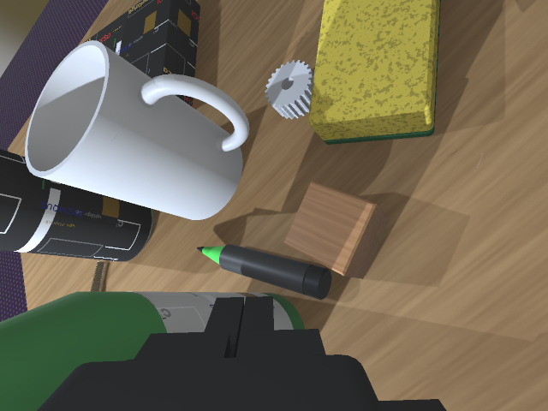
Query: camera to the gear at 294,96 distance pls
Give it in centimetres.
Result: 20.8 cm
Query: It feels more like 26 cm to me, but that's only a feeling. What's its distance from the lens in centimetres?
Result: 20.8 cm
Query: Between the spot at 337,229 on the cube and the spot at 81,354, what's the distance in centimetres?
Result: 11 cm
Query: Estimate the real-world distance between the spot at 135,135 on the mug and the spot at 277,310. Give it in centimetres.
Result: 12.3 cm
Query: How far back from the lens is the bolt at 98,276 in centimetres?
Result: 28.8 cm
